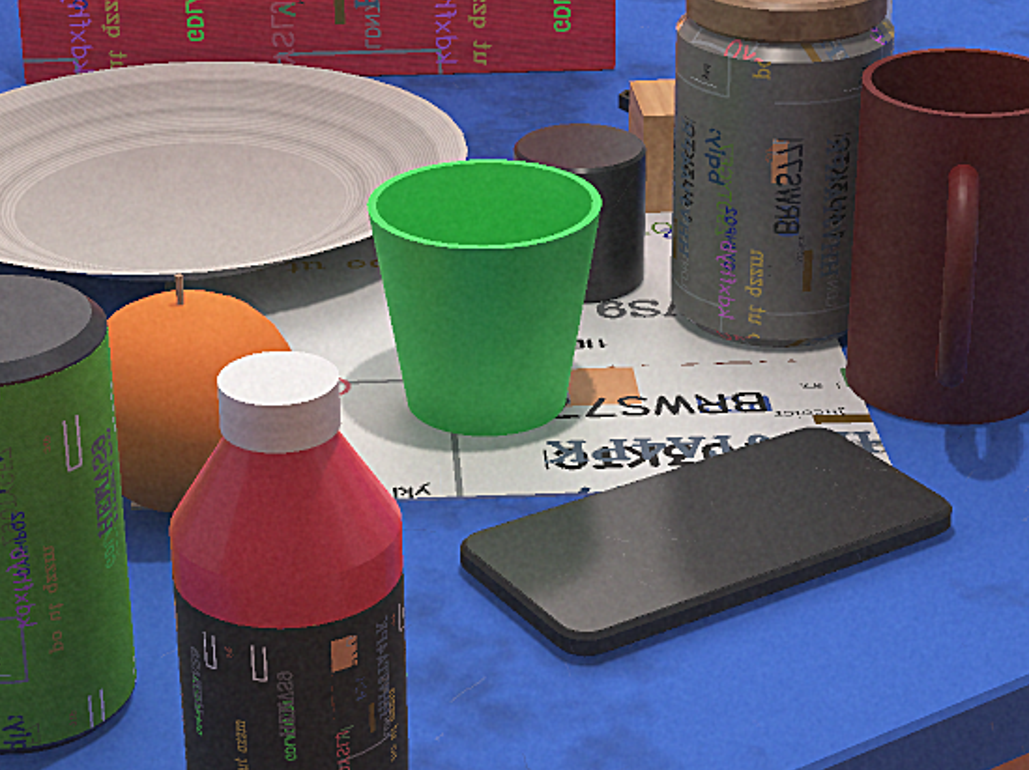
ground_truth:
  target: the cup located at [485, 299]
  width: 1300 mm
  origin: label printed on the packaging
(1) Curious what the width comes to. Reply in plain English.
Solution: Roughly 70 mm. The 1300 mm figure must have the wrong number or unit.
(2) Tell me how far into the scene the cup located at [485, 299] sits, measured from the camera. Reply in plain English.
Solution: Maybe 821 mm.
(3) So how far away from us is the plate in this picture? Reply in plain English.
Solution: It's 1083 mm away.
